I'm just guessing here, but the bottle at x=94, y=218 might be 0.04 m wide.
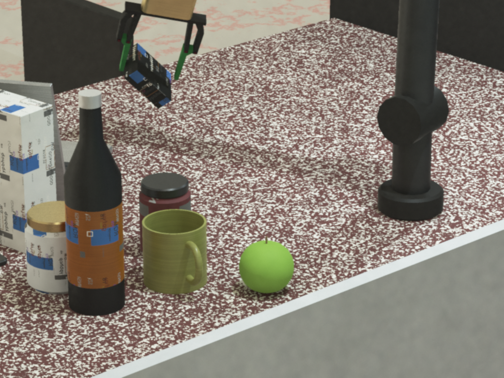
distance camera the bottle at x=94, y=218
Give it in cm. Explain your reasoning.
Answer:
Real span ≈ 7.5 cm
Edges: (65, 203), (122, 201)
Span in the image = sqrt((122 - 65)^2 + (203 - 201)^2) = 57 px
Focal length ≈ 2000 px
Distance = focal length * real span / span in the image = 2000 * 7.5 / 57 = 263.2 cm
